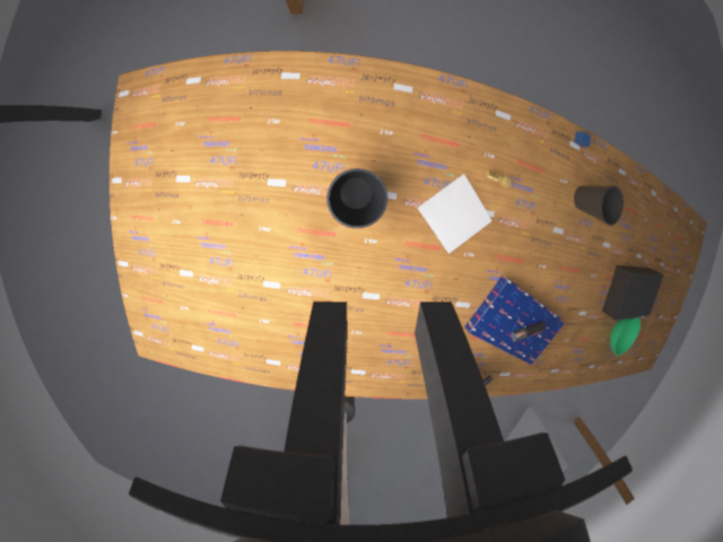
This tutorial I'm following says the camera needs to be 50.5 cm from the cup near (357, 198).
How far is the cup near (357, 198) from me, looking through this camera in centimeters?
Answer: 40.4
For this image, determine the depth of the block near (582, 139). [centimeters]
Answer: 35.1
